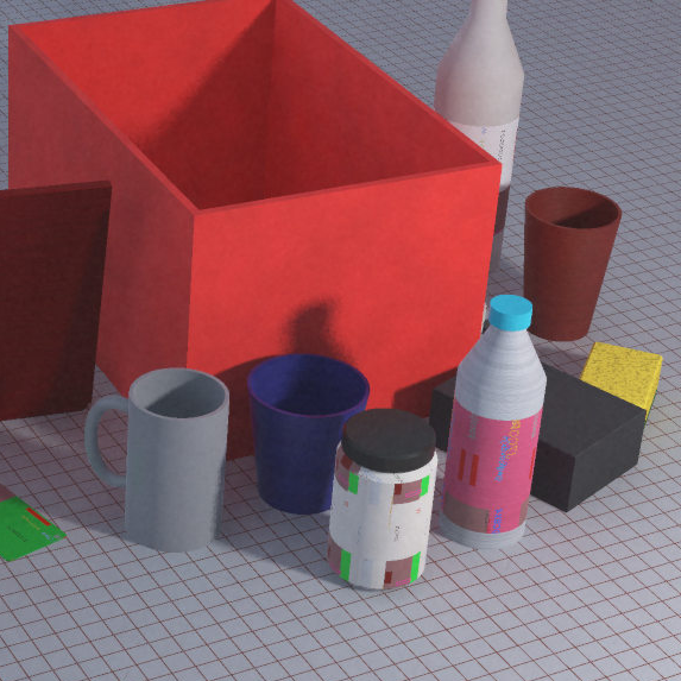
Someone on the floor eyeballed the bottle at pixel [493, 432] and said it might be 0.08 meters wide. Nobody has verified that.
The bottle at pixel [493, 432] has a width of 0.06 meters.
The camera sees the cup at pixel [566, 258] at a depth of 1.83 meters.
